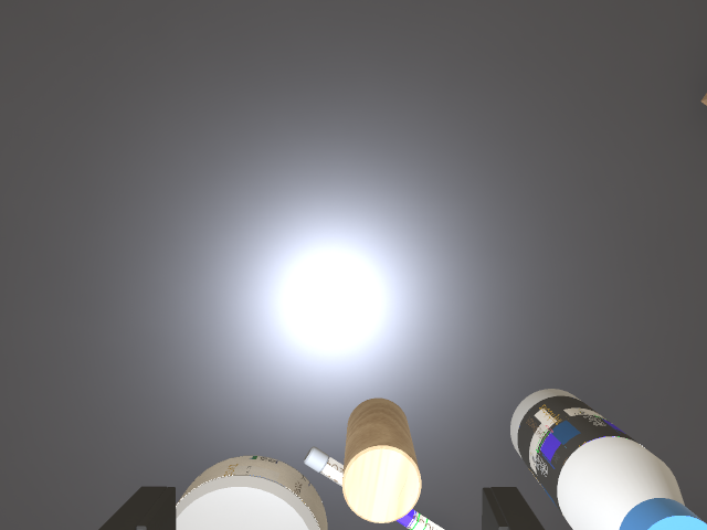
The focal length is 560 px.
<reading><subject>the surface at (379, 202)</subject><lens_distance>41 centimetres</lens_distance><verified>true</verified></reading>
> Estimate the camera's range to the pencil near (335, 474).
About 40.6 centimetres
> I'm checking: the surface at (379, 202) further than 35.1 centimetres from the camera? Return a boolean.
True
